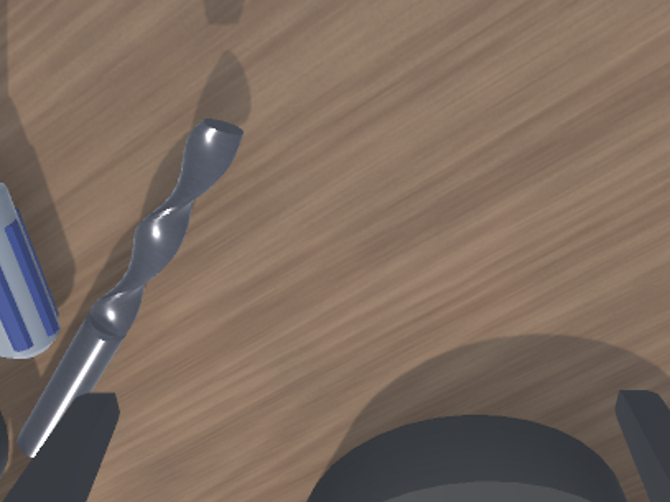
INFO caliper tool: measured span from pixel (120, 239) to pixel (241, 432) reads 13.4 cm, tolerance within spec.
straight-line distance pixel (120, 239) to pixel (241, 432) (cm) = 13.4
